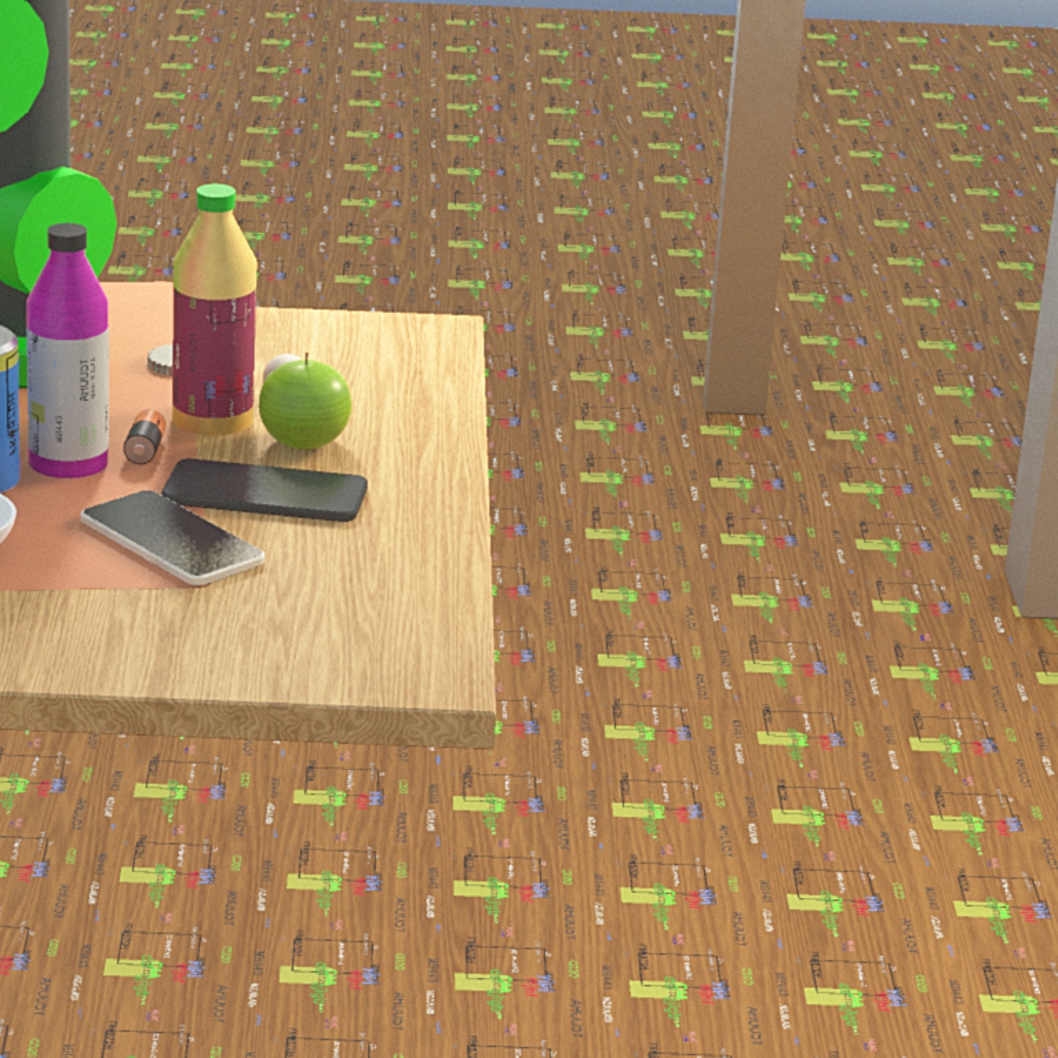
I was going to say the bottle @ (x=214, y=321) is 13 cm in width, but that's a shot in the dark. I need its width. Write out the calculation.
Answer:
Distance ~ 251.5 cm
Edges: (172, 309), (255, 309)
Apparent size = 255 - 172 = 83 px
Focal length ~ 3190 px
Physical size = distance * apparent size / focal length = 251.5 * 83 / 3190 = 6.5 cm
